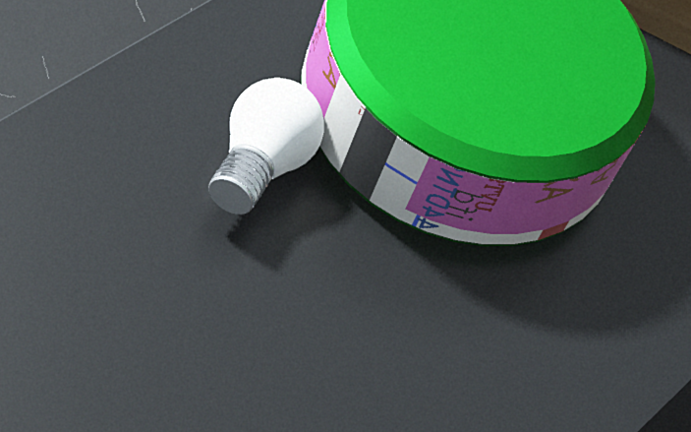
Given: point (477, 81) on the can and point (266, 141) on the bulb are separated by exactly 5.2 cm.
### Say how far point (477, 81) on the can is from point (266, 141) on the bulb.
5.2 cm

